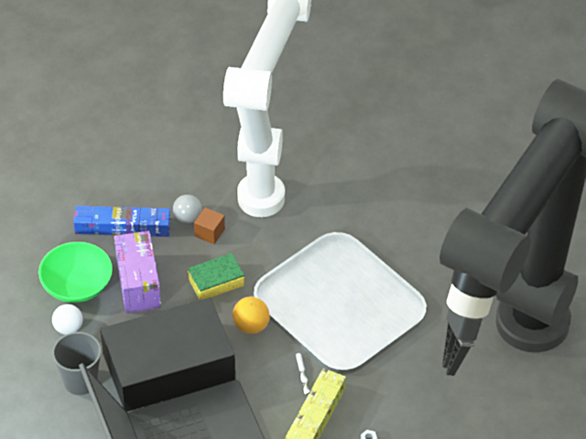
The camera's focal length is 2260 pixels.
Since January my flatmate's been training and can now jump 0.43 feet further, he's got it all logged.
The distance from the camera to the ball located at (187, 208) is 15 feet.
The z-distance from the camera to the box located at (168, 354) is 14 feet.
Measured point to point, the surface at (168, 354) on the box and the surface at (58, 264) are 1 foot apart.
